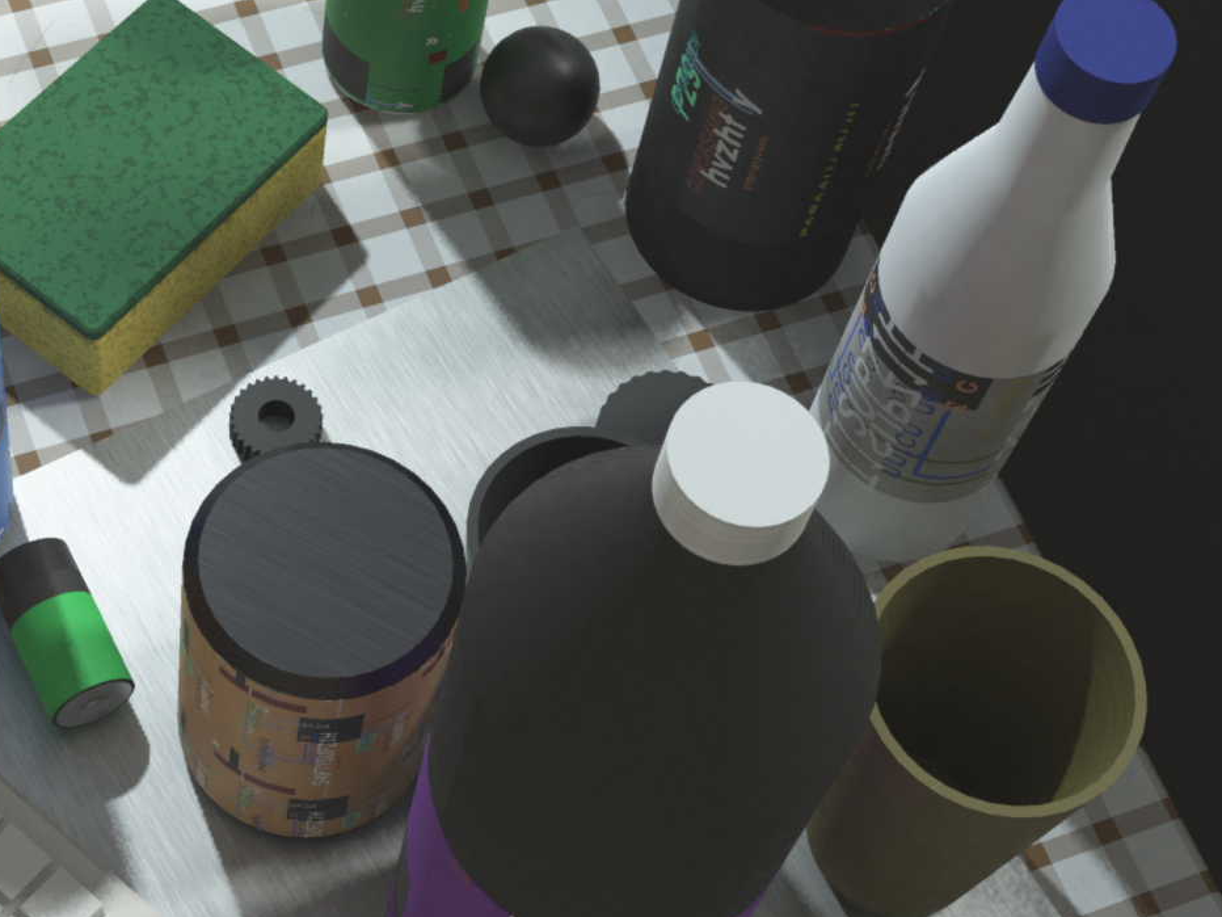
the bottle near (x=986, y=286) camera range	0.704 m
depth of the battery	0.765 m
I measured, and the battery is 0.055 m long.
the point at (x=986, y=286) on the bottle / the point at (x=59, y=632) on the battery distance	0.276 m
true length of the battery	0.055 m
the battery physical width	0.025 m
